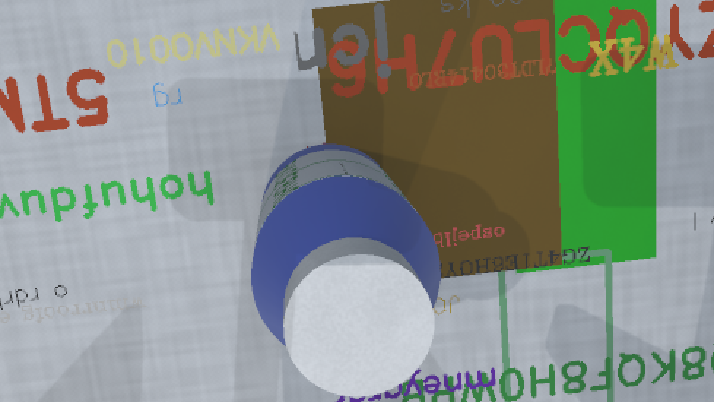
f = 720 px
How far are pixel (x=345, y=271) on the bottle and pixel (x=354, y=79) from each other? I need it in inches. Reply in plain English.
Roughly 4.4 inches.
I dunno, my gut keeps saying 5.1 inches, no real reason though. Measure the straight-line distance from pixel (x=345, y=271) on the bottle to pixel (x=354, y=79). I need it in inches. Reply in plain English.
Approximately 4.4 inches.
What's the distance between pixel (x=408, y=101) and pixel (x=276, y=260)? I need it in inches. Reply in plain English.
About 3.9 inches apart.
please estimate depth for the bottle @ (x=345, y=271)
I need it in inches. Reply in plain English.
It's about 5.5 inches away.
